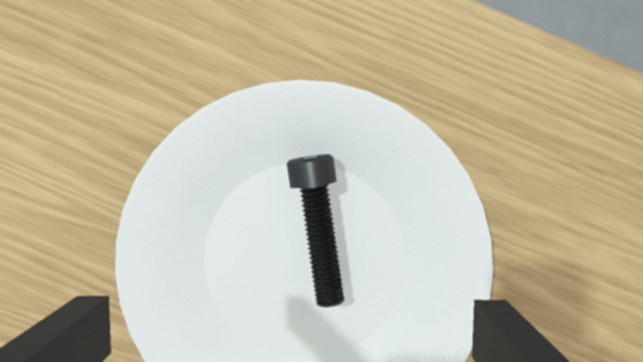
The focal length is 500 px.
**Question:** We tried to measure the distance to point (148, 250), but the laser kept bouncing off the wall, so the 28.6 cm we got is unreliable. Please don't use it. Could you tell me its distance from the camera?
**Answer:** 27.1 cm

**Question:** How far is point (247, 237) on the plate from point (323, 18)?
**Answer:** 12.6 cm

